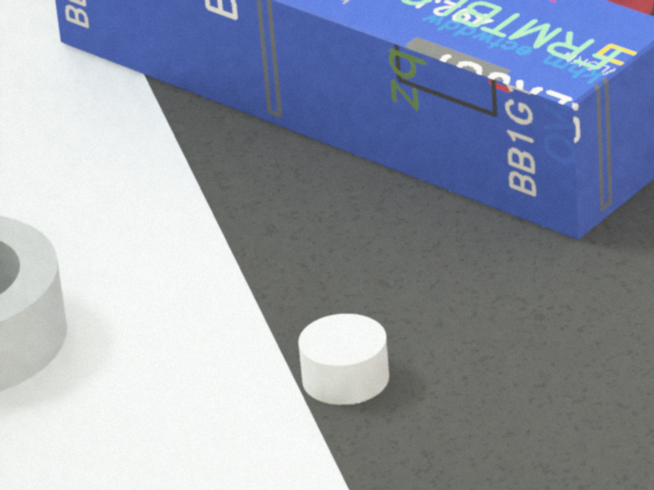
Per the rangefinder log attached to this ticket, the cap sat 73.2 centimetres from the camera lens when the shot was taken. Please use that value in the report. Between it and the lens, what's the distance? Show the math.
Distance from the camera = 73.2 cm (given)
So the depth is 73.2 cm.
